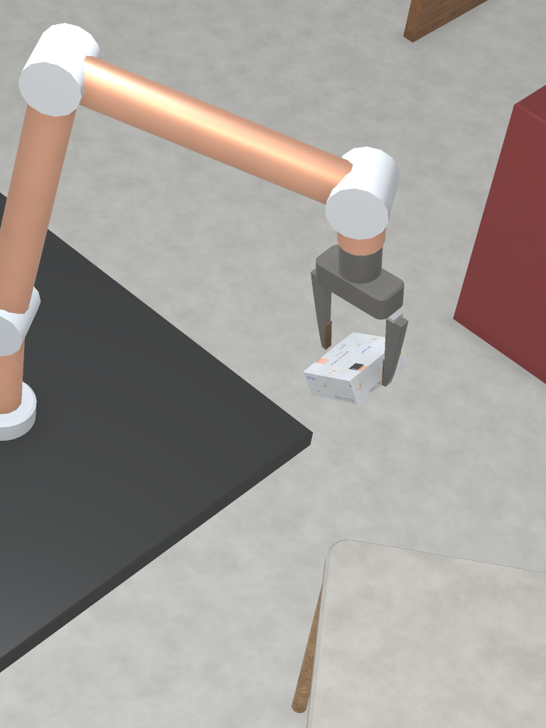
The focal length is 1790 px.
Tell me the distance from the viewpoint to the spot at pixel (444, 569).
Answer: 2.96 metres.
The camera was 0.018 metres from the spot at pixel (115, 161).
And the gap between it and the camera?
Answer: 0.018 metres can't be right. It looks like about 4.3 metres.
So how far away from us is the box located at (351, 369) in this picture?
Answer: 2.2 metres.
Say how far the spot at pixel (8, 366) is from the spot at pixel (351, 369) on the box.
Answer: 0.46 metres.
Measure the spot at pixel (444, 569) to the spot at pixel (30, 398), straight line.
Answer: 0.86 metres.
